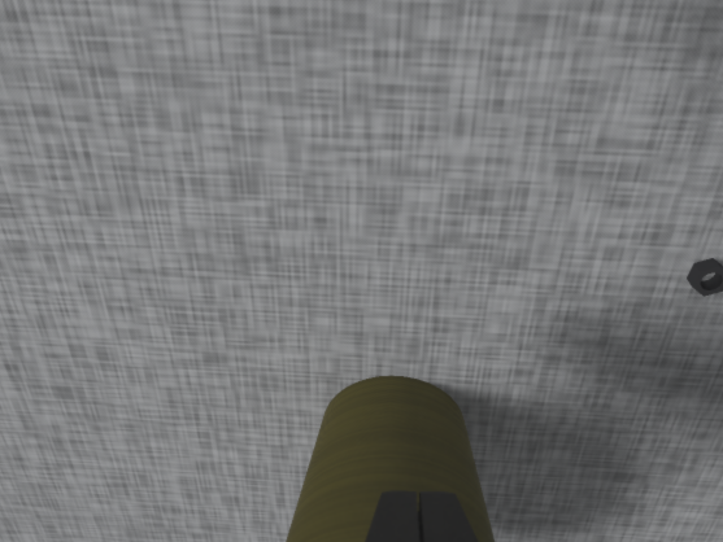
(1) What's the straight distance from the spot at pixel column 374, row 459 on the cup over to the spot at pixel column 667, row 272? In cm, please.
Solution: In the real scene, the spot at pixel column 374, row 459 on the cup and the spot at pixel column 667, row 272 are separated by 10.6 centimeters, point to point.
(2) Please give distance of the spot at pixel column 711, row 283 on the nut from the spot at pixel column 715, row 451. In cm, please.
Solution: The distance from the spot at pixel column 711, row 283 on the nut to the spot at pixel column 715, row 451 is 8.1 centimeters.
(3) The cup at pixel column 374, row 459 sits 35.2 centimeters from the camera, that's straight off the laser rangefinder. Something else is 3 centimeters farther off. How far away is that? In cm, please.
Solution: That would be 38.2 centimeters.
